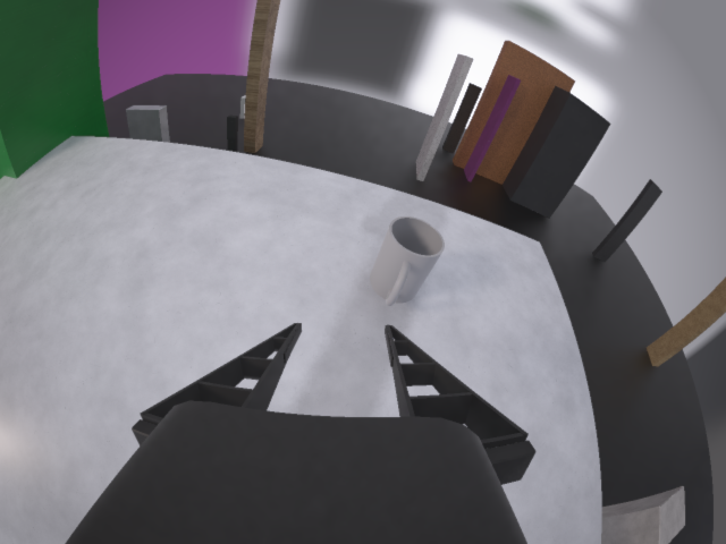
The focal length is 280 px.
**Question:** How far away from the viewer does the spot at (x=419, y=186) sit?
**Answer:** 220.5 cm

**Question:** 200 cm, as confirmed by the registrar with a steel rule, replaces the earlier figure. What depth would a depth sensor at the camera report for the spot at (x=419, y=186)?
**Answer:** 200 cm

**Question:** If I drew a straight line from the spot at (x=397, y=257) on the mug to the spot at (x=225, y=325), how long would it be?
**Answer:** 19.4 cm

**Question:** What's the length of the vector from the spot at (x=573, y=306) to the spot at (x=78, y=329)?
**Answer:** 224.9 cm

